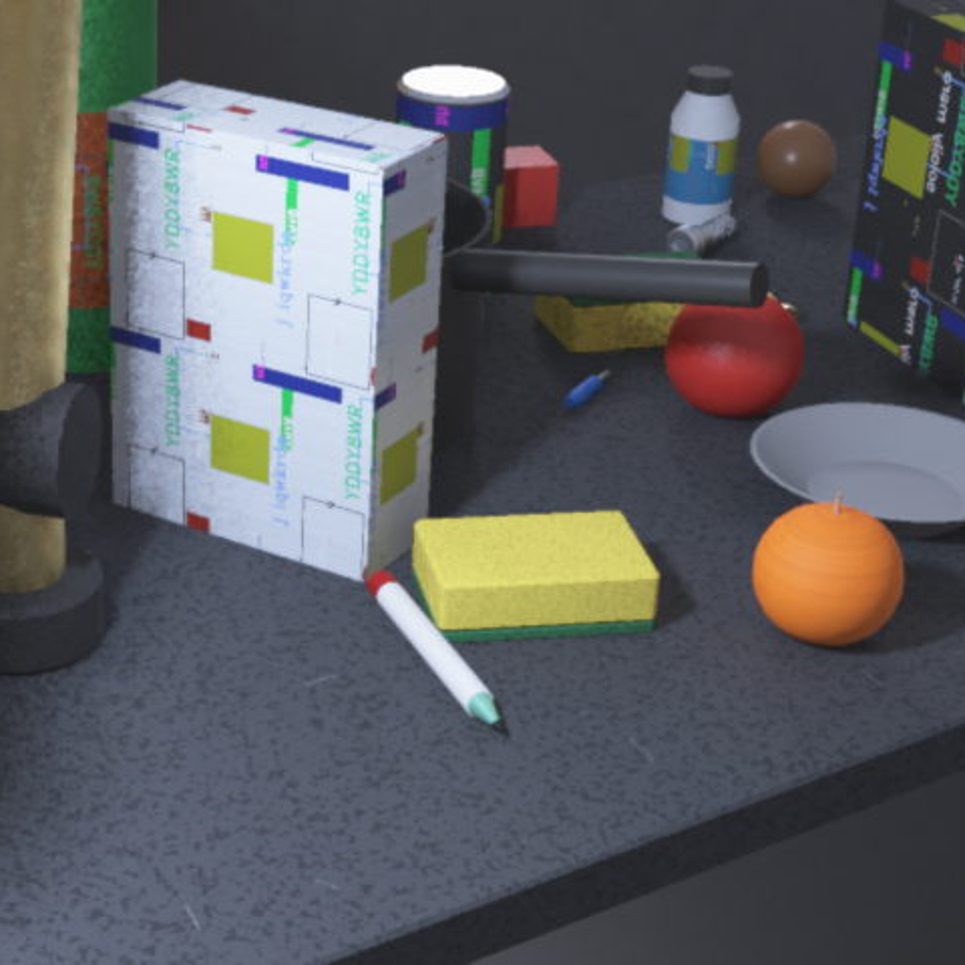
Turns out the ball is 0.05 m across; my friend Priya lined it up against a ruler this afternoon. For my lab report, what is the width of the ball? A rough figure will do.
0.05 m

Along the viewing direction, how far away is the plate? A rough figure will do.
About 1.13 m

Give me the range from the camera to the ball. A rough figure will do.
About 1.48 m

